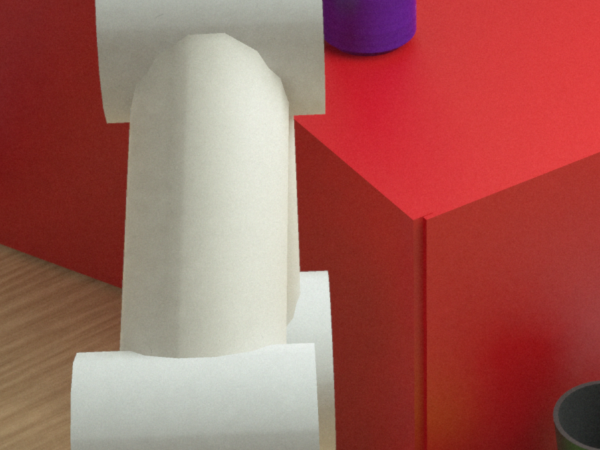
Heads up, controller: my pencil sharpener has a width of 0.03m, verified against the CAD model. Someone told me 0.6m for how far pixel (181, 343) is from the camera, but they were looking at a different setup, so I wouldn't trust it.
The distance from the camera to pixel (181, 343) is 1.2m.
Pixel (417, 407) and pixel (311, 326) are 0.13m apart.
